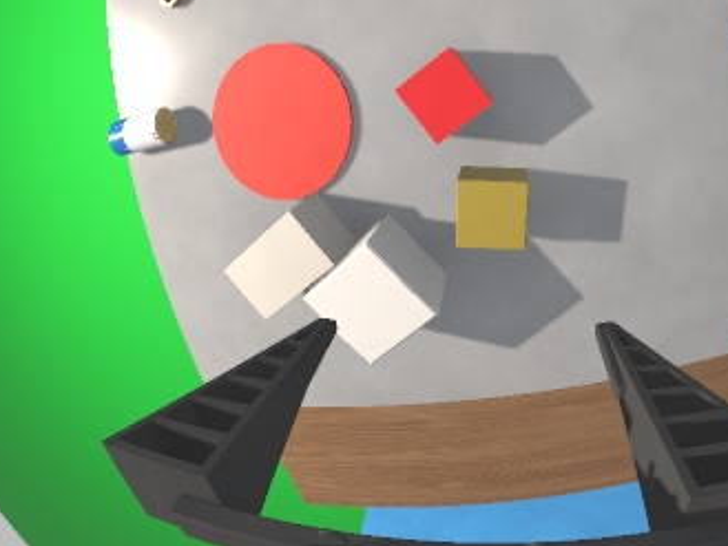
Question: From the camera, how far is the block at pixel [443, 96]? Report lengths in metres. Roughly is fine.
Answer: ~0.23m.

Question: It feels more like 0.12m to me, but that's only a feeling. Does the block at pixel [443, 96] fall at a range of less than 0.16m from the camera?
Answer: No.

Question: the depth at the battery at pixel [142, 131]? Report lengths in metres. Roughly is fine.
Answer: ~0.3m.

